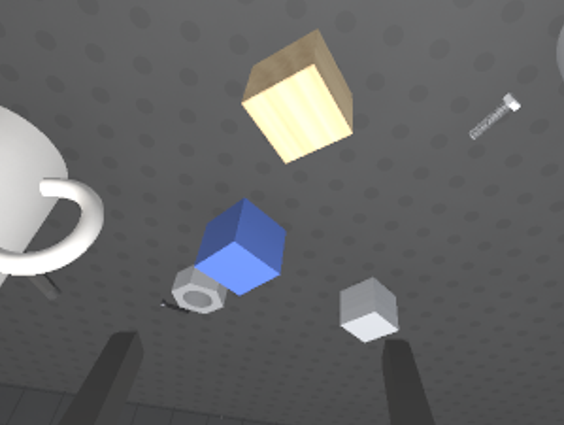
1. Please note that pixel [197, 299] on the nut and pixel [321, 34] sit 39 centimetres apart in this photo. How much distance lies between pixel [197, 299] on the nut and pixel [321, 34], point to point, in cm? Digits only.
39
